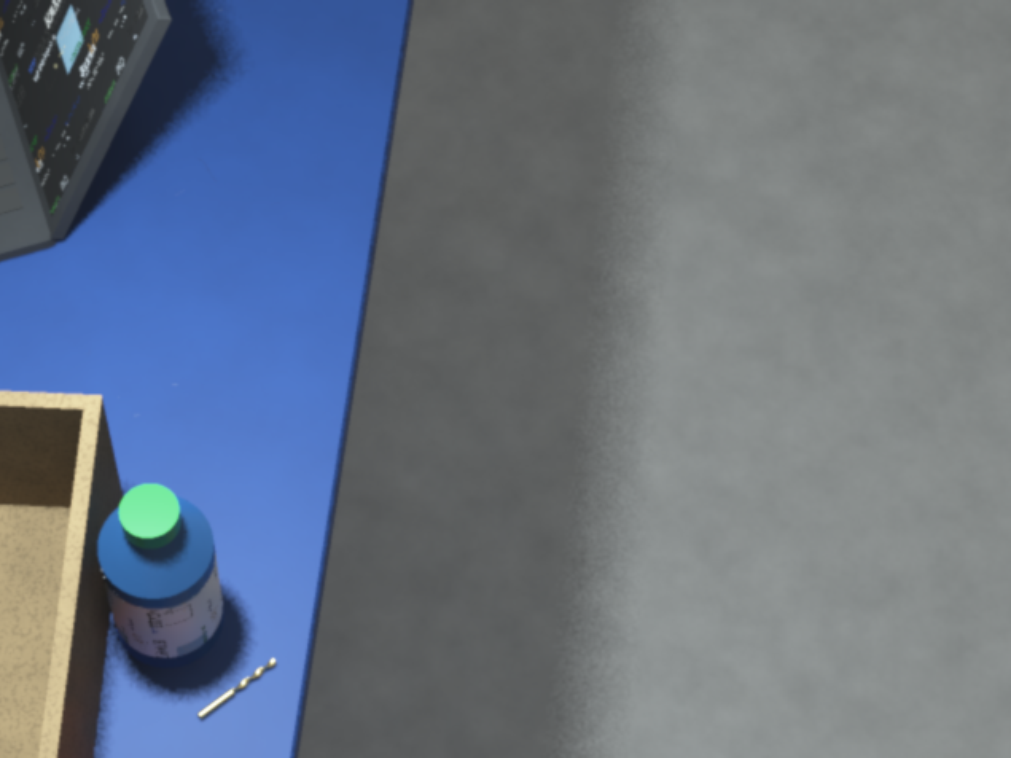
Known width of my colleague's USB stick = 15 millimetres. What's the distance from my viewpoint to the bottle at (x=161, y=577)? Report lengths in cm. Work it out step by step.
Actual span ≈ 5.8 cm
Edges: (106, 586), (217, 564)
Apparent span = √((217 - 106)² + (586 - 564)²) = 113 px
Focal length ≈ 2260 px
Depth = focal length · actual span / apparent span = 2260 · 5.8 / 113 = 116.0 cm
